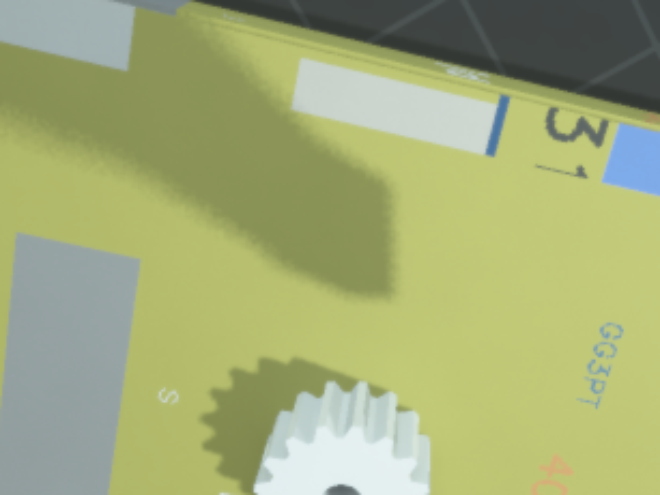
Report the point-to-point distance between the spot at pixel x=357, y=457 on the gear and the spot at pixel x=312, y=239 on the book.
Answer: 0.038 m.
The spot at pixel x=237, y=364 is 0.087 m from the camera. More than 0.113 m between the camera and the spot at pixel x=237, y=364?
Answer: Nope.
